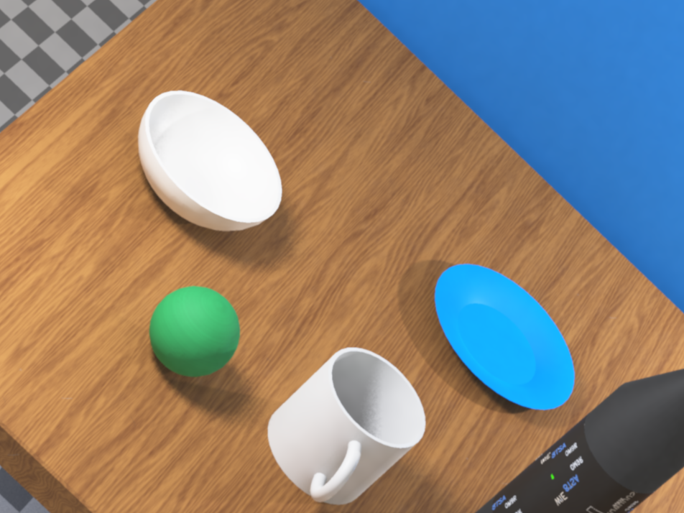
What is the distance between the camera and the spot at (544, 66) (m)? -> The spot at (544, 66) sits about 2.63 meters away.
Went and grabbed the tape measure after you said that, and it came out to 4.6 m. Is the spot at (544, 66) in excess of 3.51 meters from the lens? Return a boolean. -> true
